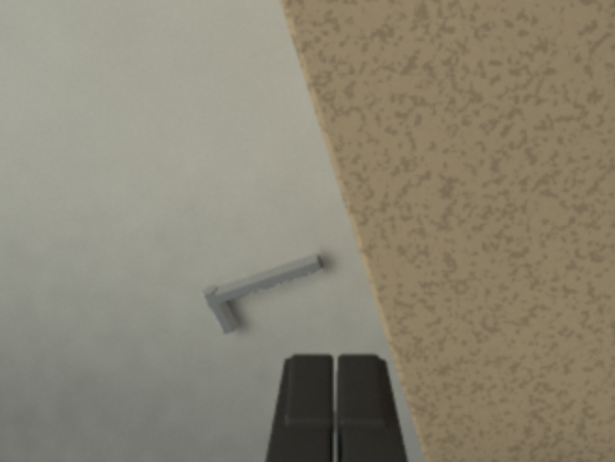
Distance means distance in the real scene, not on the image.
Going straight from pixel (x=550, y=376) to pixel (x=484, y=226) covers 0.027m.
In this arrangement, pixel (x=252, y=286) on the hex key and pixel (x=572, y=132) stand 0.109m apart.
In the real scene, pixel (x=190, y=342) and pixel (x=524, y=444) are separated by 0.11m, point to point.
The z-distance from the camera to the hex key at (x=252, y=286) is 0.178m.
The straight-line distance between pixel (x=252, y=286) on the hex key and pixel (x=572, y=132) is 0.109m.
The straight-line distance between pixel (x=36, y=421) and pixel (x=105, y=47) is 0.118m.
